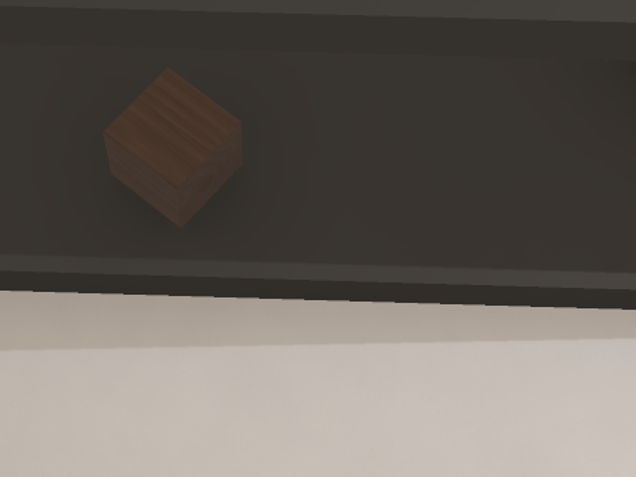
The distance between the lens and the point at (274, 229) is 48.9 cm.
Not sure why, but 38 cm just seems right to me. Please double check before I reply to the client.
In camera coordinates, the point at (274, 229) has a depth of 48.9 cm.
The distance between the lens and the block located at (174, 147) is 46.7 cm.
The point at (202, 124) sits 47.1 cm from the camera.
